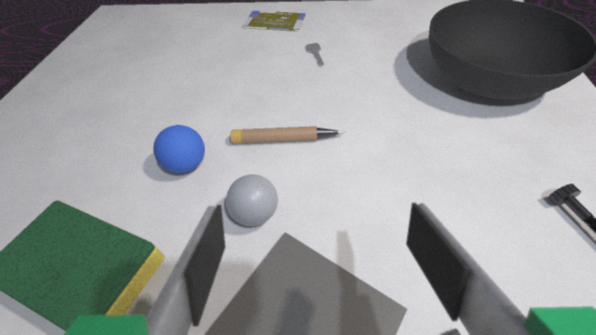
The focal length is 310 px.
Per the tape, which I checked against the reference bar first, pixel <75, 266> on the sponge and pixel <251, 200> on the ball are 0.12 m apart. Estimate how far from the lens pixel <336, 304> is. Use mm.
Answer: Approx. 193mm
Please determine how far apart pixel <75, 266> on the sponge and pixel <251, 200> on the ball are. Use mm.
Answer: 120mm
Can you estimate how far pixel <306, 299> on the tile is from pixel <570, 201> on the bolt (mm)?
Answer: Approx. 202mm
